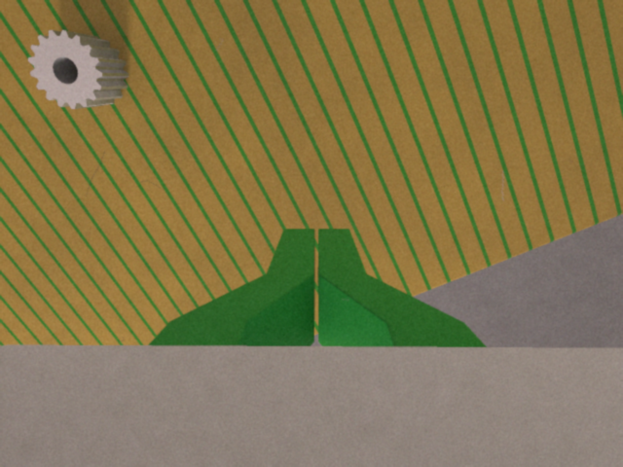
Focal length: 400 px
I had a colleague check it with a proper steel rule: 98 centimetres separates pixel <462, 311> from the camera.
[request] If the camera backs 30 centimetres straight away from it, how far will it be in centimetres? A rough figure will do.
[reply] 128 centimetres
